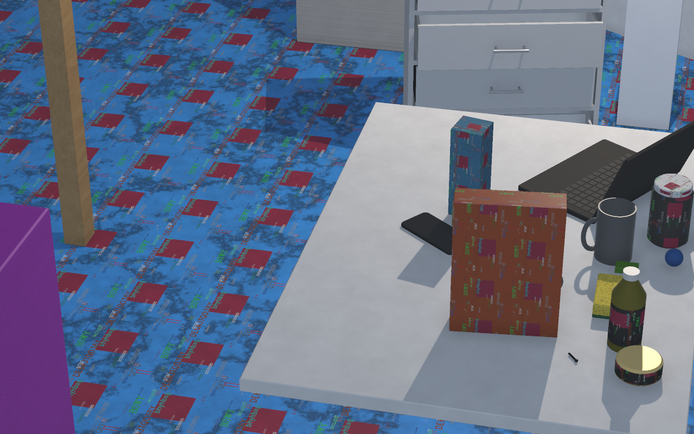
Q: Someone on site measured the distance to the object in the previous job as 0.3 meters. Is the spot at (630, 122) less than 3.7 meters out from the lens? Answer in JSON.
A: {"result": false}
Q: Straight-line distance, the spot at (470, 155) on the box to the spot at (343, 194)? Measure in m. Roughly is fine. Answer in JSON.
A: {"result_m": 0.3}
